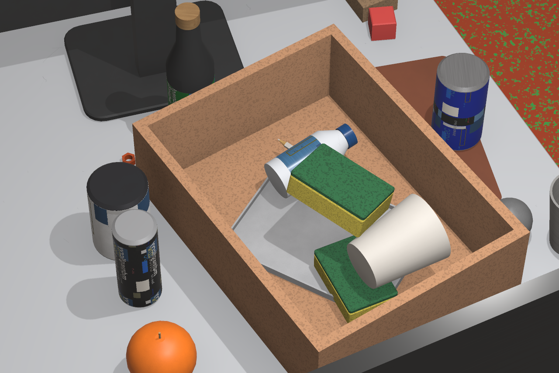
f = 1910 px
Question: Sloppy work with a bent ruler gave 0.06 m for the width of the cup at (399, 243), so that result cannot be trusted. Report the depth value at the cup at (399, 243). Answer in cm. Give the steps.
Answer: Physical span ≈ 7.5 cm
Edge pixels: (380, 218), (415, 271)
Span in the image = √((415 - 380)² + (271 - 218)²) = 64 px
Depth = focal length × physical span / span in the image = 1910 × 7.5 / 64 = 223.8 cm
